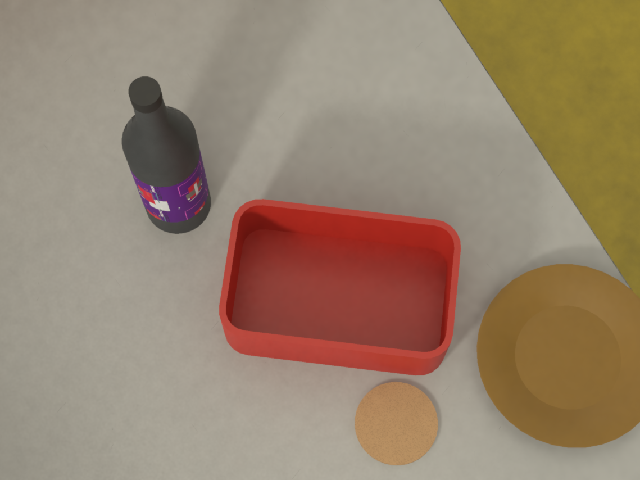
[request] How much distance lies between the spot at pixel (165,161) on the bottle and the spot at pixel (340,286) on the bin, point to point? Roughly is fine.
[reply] 0.3 meters
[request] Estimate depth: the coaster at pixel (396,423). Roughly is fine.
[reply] 1.4 meters
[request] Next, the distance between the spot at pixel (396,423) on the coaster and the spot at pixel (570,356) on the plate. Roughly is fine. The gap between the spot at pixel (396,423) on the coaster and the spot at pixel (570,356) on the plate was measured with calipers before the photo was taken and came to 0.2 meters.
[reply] 0.2 meters
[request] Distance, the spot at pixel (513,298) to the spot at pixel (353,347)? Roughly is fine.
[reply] 0.2 meters
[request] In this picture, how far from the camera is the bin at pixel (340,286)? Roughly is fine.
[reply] 1.3 meters
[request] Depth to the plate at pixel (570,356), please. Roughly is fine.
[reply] 1.3 meters
